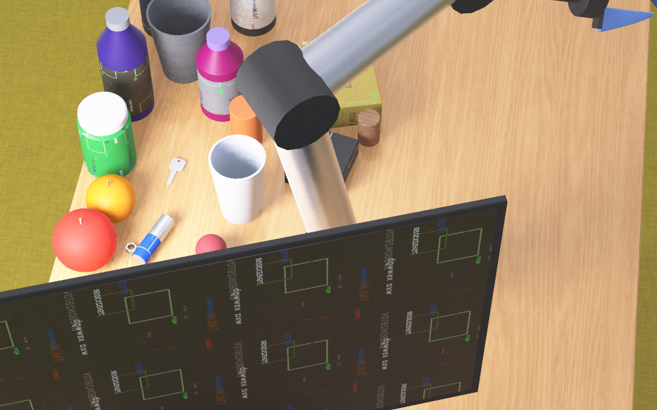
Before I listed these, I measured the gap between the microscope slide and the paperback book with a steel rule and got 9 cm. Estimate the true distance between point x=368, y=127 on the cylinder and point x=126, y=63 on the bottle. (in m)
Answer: 0.32 meters
